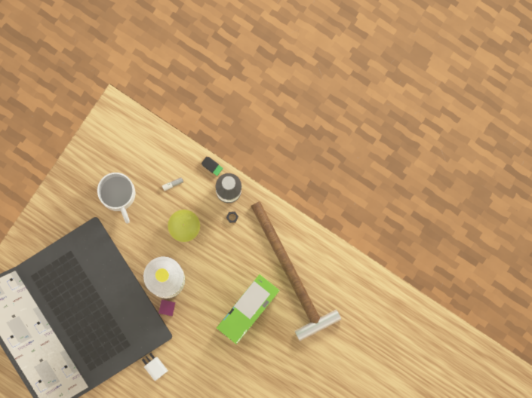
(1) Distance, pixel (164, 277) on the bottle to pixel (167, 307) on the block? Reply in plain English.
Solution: Somewhere around 0.28 metres.
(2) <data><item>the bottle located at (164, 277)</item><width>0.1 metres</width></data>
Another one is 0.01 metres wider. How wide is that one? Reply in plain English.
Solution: That would be 0.11 metres.
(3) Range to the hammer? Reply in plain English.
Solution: The camera is 5.05 metres from the hammer.
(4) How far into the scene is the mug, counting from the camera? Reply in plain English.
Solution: 5.09 metres from the camera.
